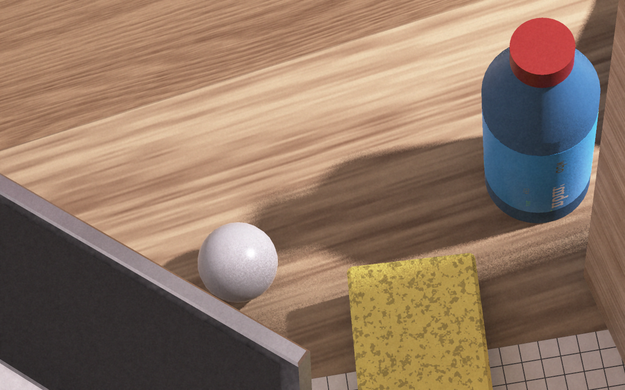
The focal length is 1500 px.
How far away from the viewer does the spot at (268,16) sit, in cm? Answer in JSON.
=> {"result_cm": 175.5}
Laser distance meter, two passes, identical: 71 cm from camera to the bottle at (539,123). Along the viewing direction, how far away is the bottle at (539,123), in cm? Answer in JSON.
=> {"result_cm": 71}
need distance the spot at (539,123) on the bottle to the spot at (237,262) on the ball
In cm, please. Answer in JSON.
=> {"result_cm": 17.5}
